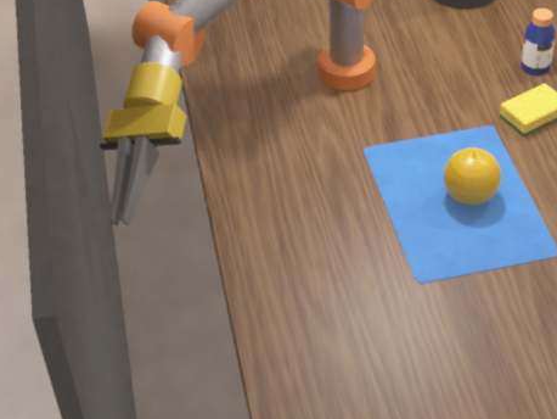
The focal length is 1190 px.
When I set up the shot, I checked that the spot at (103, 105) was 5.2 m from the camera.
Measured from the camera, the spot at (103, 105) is 5.2 m away.
